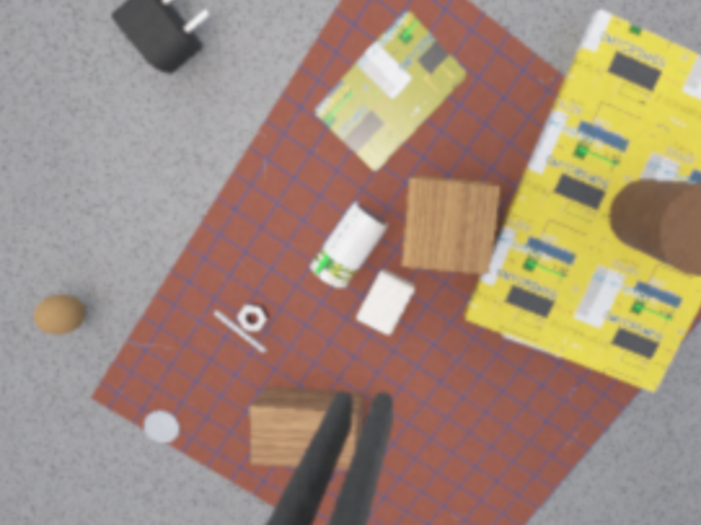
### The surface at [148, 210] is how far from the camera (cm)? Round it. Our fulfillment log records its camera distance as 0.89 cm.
I think there's been a mix-up: it looks like 36 cm, not 0.89 cm.

